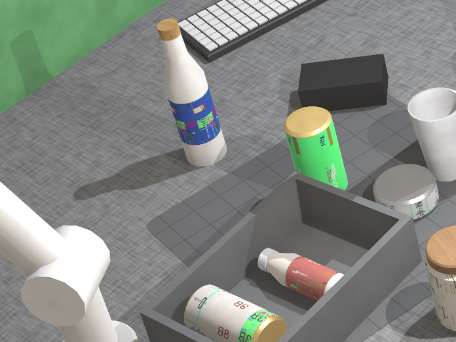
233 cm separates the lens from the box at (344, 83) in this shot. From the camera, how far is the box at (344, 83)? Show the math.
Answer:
Depth ≈ 233.0 cm (as stated)
So the depth is 233.0 cm.
